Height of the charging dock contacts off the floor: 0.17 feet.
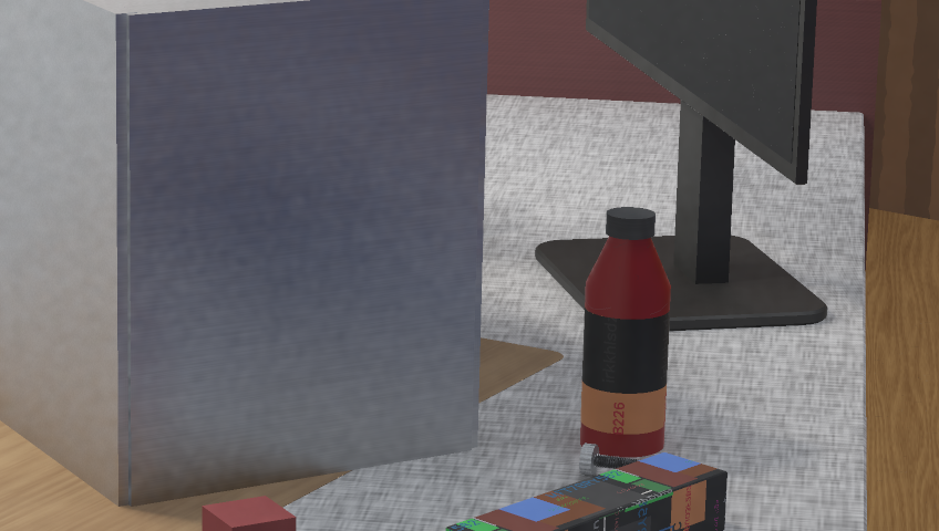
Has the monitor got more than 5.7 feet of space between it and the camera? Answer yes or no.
yes
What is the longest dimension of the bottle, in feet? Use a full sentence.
The true length of the bottle, not its pixel size, is 0.5 feet.
